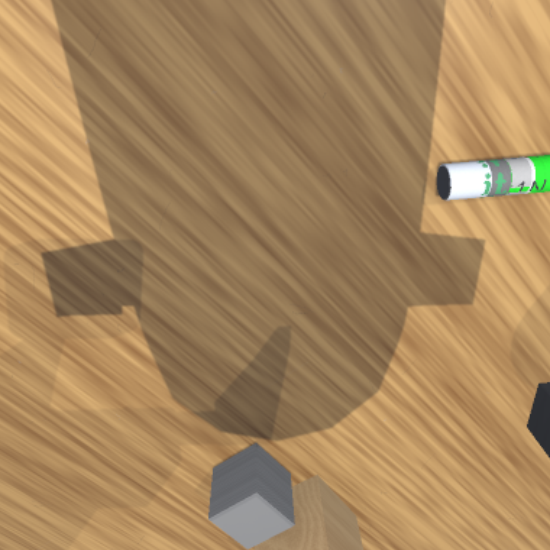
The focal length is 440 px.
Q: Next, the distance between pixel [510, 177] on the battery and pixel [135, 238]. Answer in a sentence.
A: I get 15.1 cm.
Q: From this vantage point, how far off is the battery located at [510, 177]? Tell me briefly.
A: 16.6 cm or so.
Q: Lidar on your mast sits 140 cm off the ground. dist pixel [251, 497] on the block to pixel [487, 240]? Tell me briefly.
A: ~16.2 cm
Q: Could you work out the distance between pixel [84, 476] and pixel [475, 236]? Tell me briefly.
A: Just about 24.3 cm.
